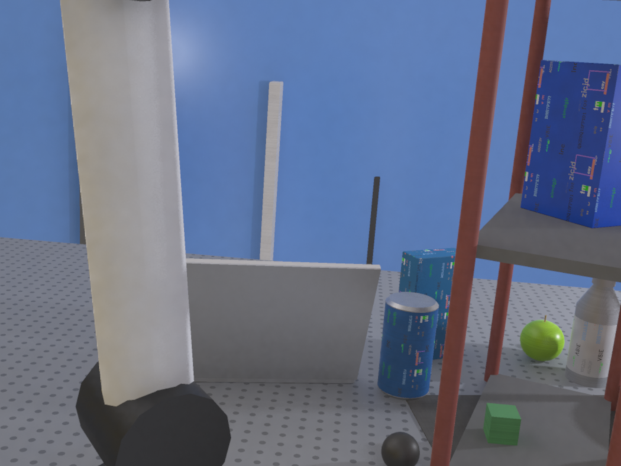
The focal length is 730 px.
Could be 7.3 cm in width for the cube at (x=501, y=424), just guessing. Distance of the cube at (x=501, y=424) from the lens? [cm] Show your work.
Physical size ≈ 3.9 cm
Opposite edges: (483, 422), (520, 426)
Size in the image = √((520 - 483)² + (426 - 422)²) = 37 px
Depth = focal length · physical size / size in the image = 730 · 3.9 / 37 = 76.9 cm
